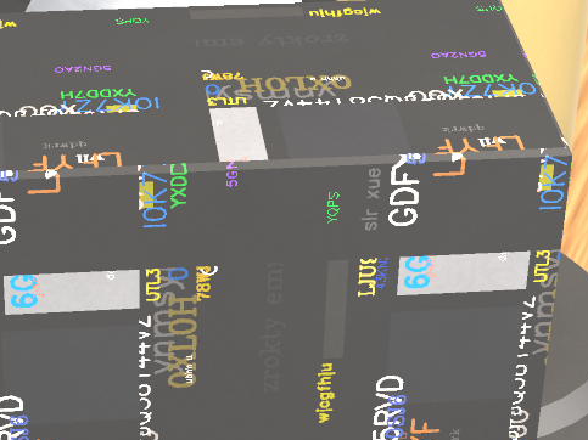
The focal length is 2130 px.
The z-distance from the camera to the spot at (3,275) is 27 cm.
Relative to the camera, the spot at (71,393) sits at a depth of 29 cm.
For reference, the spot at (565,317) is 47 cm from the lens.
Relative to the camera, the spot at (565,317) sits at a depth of 47 cm.
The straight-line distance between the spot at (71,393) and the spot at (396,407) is 4 cm.
